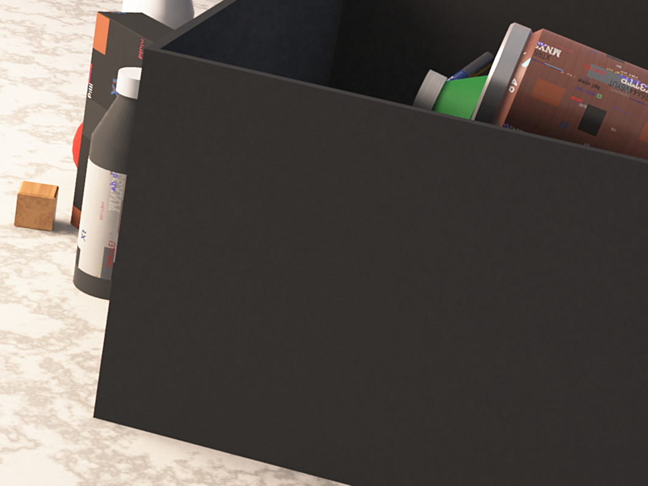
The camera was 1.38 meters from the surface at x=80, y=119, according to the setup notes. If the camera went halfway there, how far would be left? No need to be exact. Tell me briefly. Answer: That comes to 0.69 meters.
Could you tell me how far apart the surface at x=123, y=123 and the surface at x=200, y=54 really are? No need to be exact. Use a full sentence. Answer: The segment joining the surface at x=123, y=123 and the surface at x=200, y=54 has a length of 0.12 meters.
